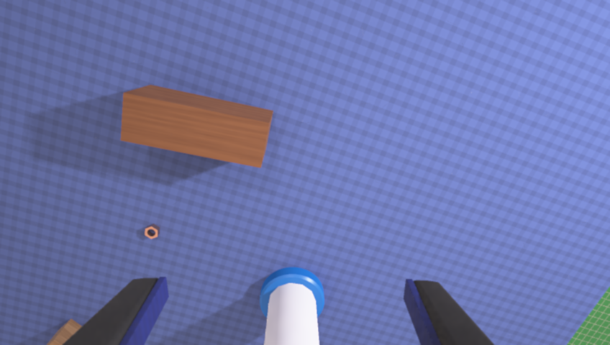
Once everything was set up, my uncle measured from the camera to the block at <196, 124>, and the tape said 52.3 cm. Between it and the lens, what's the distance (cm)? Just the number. 52.3
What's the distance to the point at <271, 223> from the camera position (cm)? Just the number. 68.7
